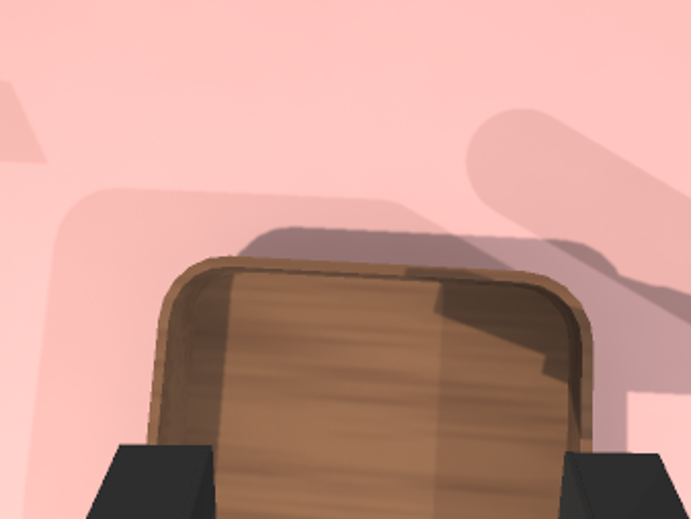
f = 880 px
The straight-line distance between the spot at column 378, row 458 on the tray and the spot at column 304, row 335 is 3.9 cm.
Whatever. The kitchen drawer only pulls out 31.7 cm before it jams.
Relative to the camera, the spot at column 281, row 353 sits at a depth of 25.3 cm.
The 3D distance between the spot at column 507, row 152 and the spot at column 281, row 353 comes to 8.7 cm.
